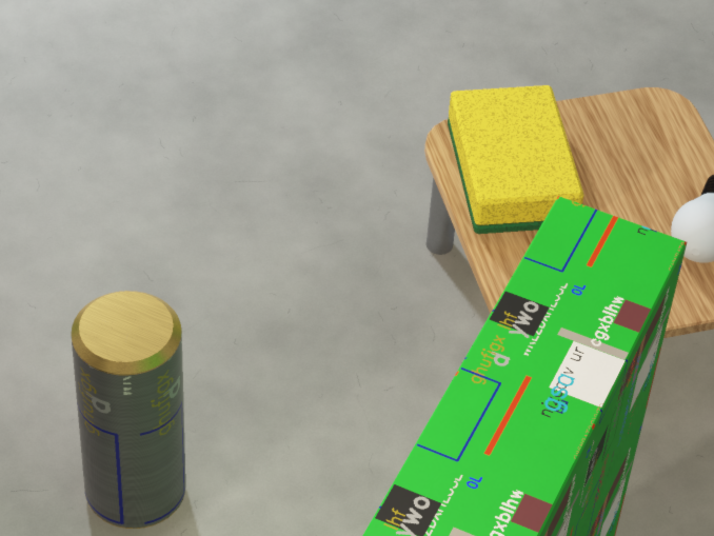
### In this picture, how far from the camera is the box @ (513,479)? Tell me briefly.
Around 73 cm.

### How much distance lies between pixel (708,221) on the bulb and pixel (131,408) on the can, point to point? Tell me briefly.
Around 31.7 cm, point to point.

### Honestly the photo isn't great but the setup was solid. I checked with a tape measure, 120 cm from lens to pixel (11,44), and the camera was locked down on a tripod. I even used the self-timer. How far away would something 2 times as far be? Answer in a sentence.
That would be 240 cm.

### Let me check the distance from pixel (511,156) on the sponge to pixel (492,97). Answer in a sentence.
It comes to 4.3 cm.

